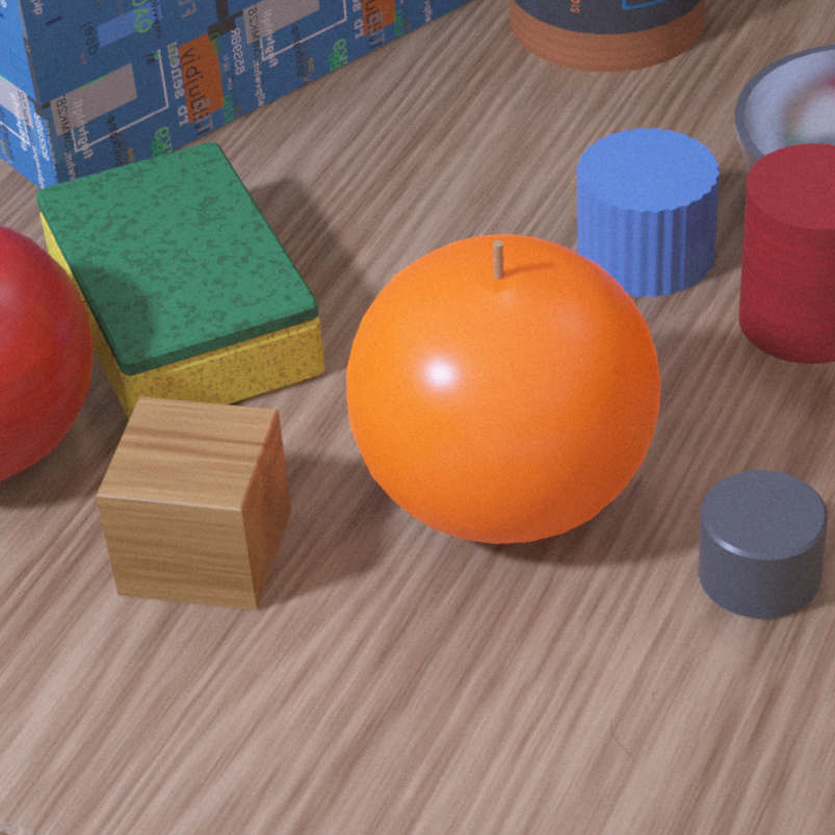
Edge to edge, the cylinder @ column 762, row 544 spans 3 cm.
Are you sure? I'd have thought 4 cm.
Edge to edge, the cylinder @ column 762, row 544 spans 3 cm.
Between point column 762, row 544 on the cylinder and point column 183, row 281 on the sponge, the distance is 19 cm.
